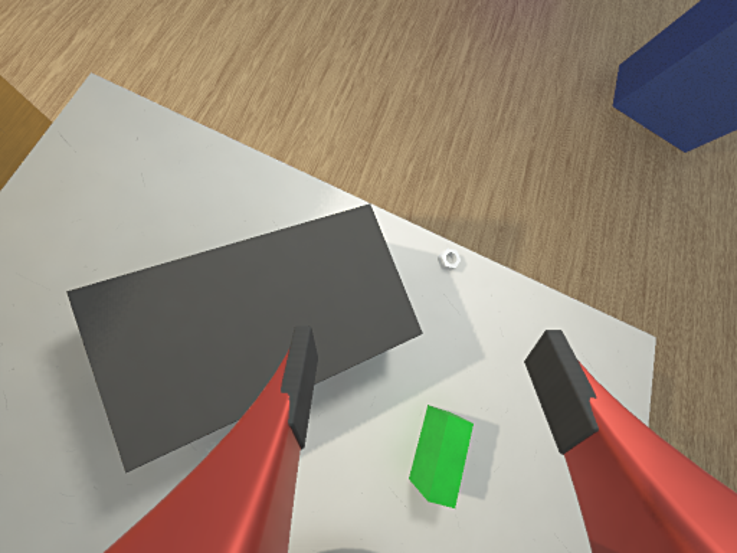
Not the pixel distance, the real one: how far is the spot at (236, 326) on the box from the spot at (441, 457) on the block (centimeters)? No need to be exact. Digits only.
25
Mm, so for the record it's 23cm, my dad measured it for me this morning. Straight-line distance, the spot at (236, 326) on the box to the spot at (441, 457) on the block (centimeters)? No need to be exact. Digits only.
23
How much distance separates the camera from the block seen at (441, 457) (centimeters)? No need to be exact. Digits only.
30
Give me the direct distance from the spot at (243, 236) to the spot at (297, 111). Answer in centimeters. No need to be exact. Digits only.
86
